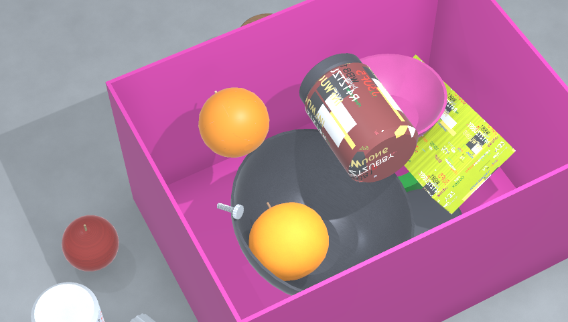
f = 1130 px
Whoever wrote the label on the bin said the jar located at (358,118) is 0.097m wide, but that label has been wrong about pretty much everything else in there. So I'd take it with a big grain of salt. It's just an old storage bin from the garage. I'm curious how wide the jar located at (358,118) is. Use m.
0.077m

